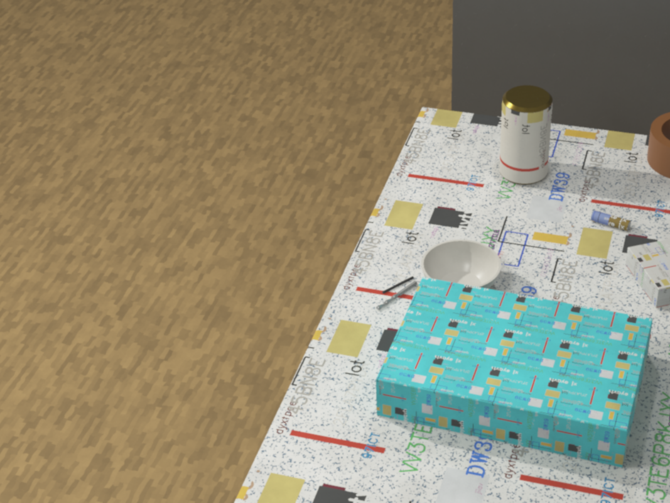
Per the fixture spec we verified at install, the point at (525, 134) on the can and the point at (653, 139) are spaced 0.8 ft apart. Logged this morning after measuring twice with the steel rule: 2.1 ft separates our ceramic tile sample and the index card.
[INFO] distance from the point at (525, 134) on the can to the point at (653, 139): 0.8 ft
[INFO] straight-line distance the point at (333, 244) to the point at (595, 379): 7.8 ft
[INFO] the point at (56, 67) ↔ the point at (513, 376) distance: 12.1 ft
